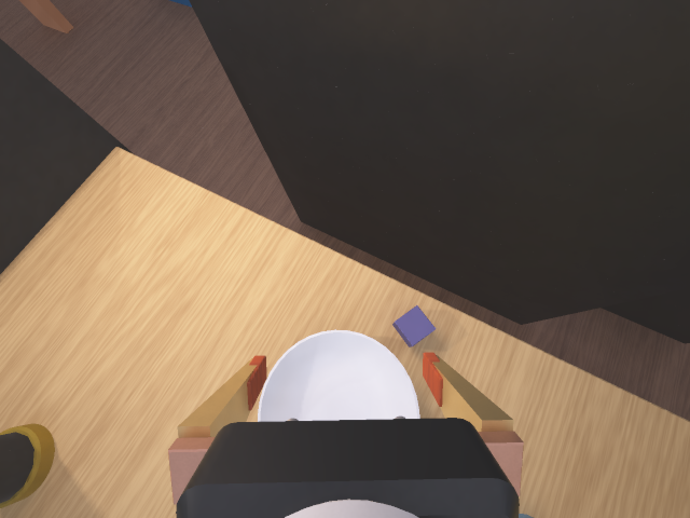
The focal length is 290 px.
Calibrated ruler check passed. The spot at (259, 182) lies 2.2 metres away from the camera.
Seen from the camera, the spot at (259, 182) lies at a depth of 2.2 metres.
